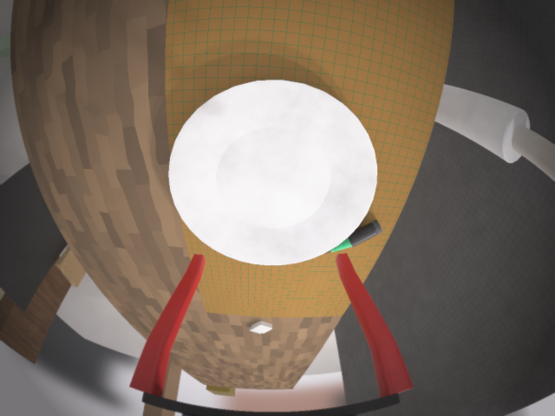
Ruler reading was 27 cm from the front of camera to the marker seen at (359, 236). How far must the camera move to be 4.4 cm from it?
That would be 22.6 cm.
